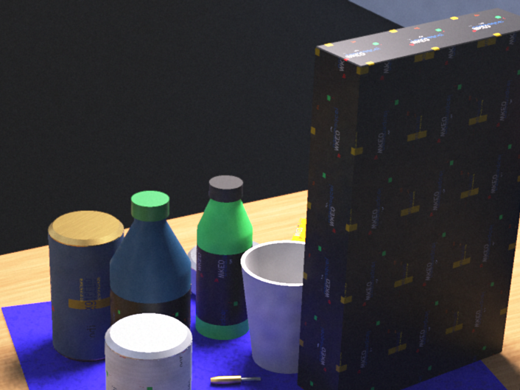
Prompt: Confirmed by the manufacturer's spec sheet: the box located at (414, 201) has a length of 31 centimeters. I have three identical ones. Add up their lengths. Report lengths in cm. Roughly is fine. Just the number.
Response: 93

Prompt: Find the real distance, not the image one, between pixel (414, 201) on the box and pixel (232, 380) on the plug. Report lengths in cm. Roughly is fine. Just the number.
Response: 22

